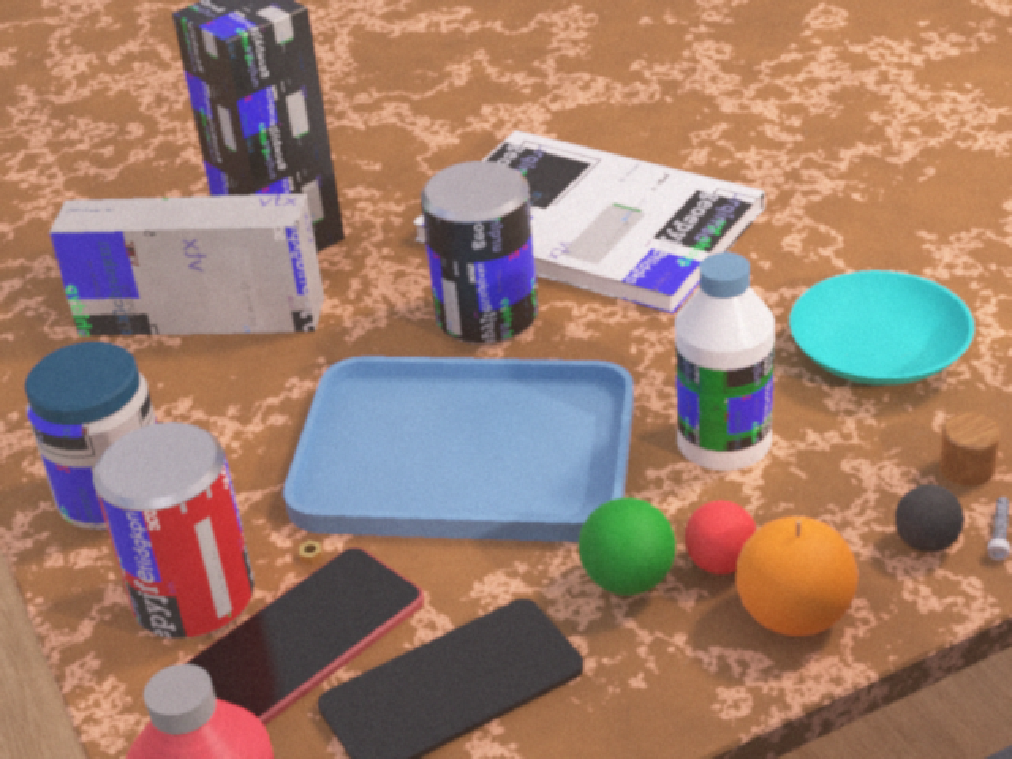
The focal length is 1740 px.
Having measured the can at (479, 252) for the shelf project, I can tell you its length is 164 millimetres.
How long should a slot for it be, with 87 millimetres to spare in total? 251 millimetres
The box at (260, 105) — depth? ~1587 millimetres
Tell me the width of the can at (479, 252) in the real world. ~95 millimetres
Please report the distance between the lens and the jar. ~1343 millimetres
